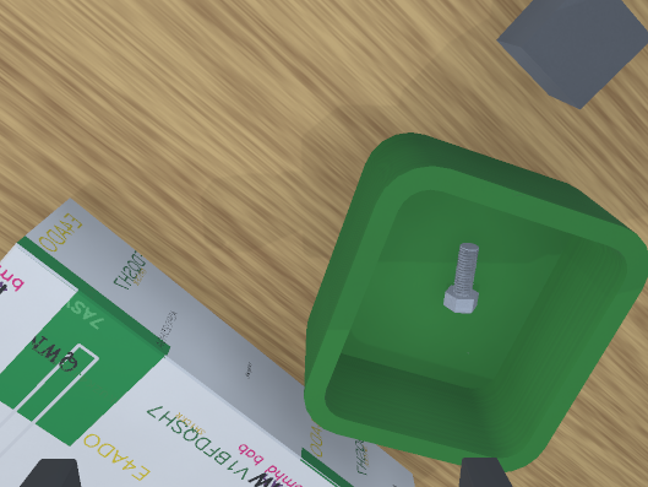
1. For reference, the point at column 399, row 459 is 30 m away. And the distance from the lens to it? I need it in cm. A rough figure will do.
It looks closer to 30 cm, so I'd double-check that 30 m.
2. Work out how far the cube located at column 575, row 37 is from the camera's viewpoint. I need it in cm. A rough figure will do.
Approx. 19 cm.
